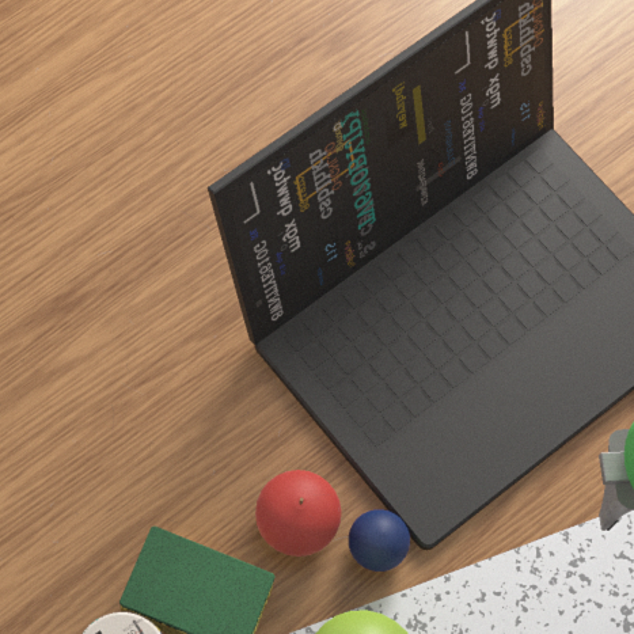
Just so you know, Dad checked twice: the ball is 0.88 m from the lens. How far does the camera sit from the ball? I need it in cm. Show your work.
Depth ≈ 88.0 cm, as given
So the depth is 88.0 cm.
